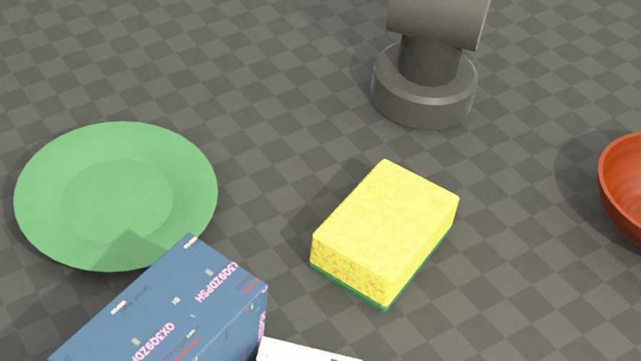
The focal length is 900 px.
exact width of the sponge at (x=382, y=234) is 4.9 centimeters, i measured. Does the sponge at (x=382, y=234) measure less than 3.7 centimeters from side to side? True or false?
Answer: False.
